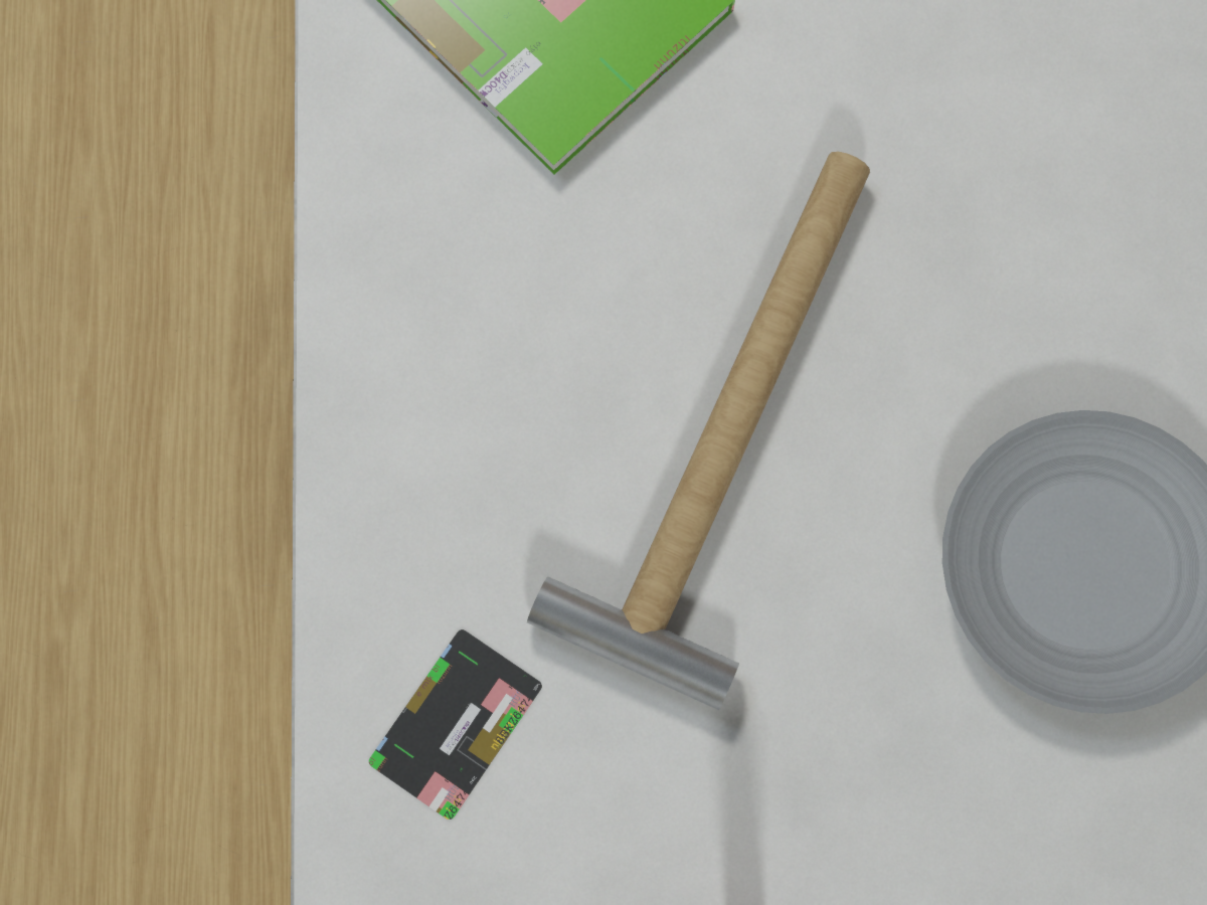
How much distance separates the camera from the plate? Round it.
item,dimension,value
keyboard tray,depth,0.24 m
approximately 0.98 m

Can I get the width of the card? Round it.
approximately 0.05 m

